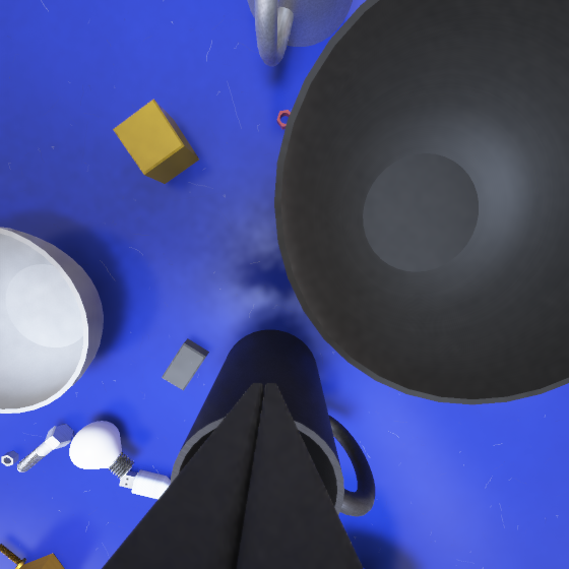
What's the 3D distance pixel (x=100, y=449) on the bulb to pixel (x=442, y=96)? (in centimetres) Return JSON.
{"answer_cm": 33.1}
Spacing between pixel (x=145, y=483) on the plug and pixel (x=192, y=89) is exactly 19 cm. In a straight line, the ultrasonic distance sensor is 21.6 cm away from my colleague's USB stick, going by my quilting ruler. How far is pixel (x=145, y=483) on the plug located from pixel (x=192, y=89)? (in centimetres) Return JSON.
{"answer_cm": 19}
